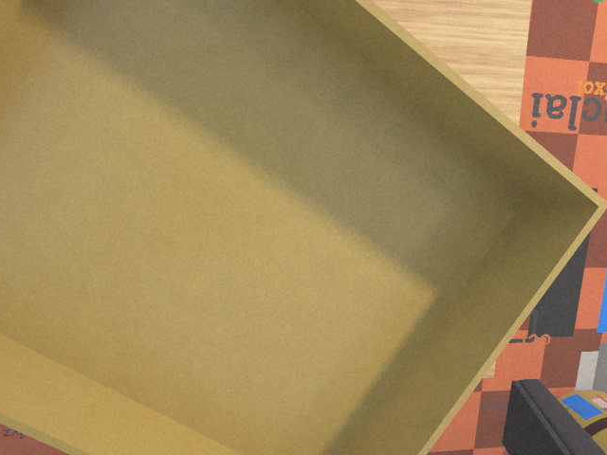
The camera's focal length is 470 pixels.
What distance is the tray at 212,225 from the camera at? approximately 218mm
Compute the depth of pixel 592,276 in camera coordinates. approximately 265mm
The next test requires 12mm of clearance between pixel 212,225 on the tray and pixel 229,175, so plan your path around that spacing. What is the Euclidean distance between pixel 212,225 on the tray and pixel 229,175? approximately 24mm
